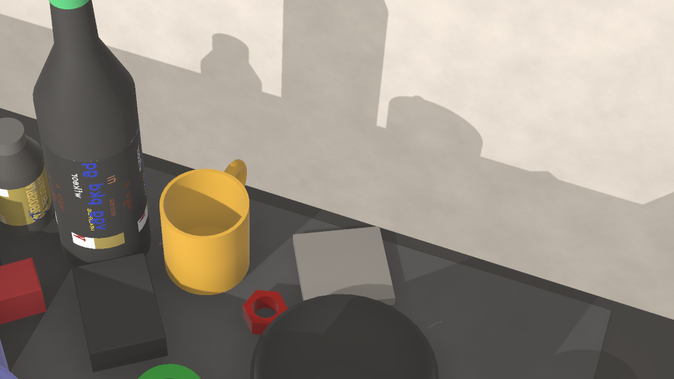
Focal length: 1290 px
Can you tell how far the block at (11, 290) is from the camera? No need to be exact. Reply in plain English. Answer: Maybe 102 centimetres.
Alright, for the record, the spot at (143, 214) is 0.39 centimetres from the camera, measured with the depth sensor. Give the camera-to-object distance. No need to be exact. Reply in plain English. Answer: That 0.39 centimetres doesn't fit this picture. I'd estimate 105 centimetres.
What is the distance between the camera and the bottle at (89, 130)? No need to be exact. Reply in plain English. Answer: Somewhere near 93 centimetres.
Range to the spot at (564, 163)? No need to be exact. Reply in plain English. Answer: Maybe 136 centimetres.
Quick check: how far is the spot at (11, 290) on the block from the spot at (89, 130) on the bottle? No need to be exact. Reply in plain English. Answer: About 17 centimetres, straight-line.
